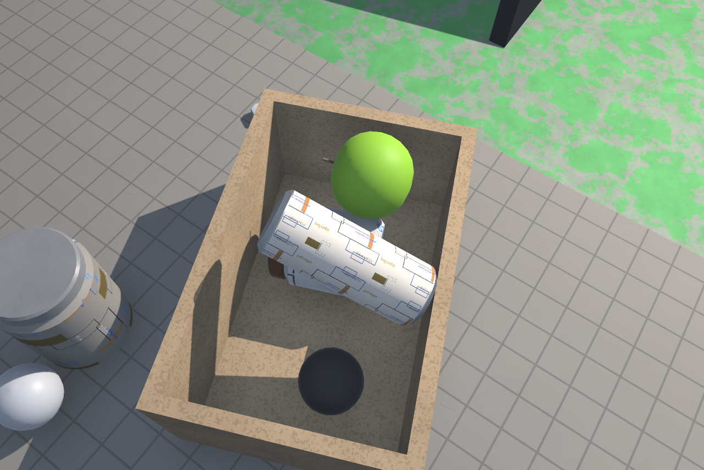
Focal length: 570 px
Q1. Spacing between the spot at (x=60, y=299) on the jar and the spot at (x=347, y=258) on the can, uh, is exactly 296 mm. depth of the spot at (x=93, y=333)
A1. The depth is 655 mm.

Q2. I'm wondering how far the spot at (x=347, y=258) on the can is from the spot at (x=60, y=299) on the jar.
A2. That's given as 296 mm.

